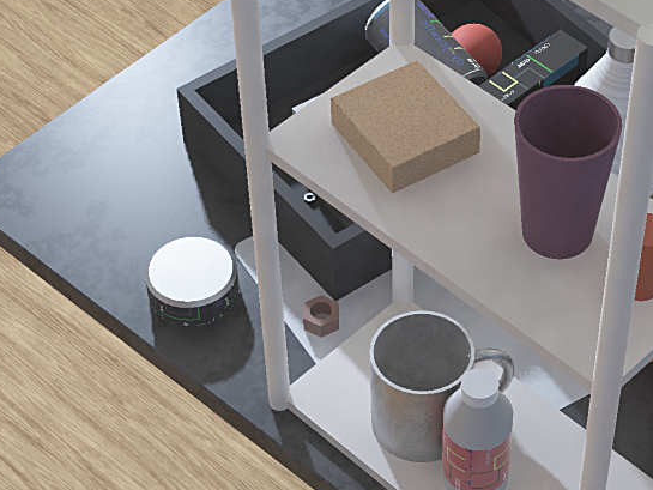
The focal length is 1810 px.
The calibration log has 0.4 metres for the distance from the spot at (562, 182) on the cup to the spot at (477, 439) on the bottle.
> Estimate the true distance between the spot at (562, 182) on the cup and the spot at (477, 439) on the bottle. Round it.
It comes to 0.4 metres.
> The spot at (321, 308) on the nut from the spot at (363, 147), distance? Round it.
0.5 metres
